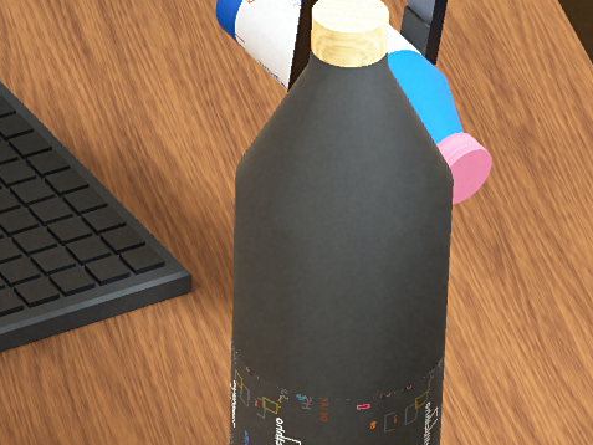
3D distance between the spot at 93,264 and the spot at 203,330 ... 0.2 feet
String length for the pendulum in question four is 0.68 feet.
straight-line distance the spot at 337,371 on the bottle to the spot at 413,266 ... 0.2 feet
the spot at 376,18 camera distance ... 5.9 feet
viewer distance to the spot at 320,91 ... 5.9 feet
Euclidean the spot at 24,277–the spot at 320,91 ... 1.3 feet
